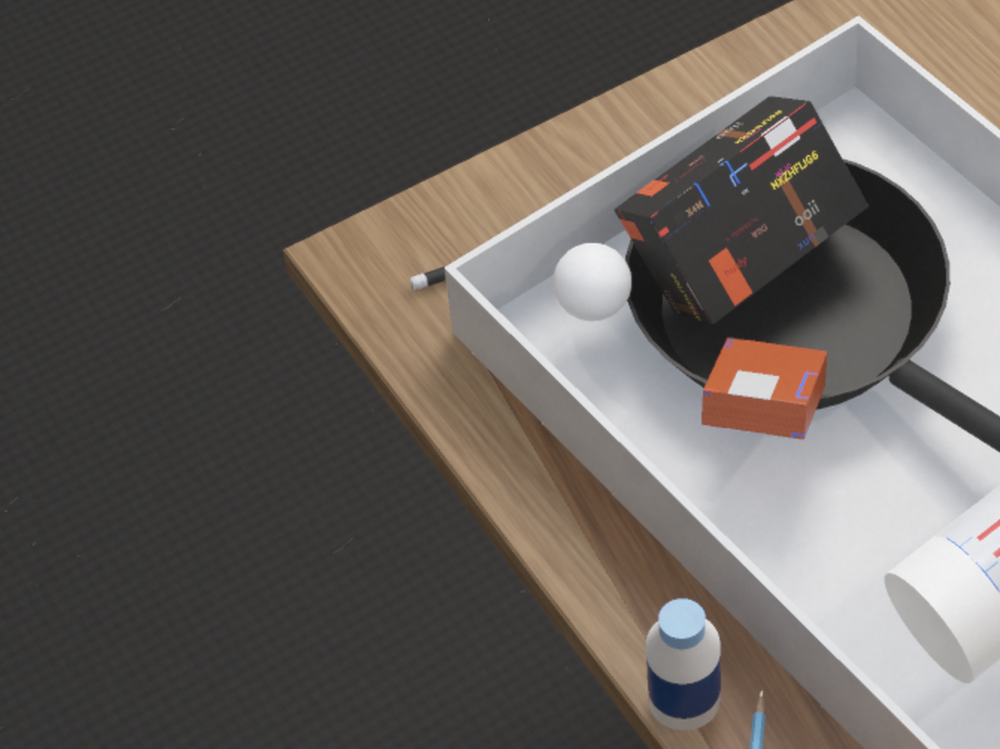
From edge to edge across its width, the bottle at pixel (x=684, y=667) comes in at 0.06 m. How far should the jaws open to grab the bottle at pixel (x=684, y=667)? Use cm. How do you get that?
Real span = 6.0 cm (given)
Answer: 6.0 cm
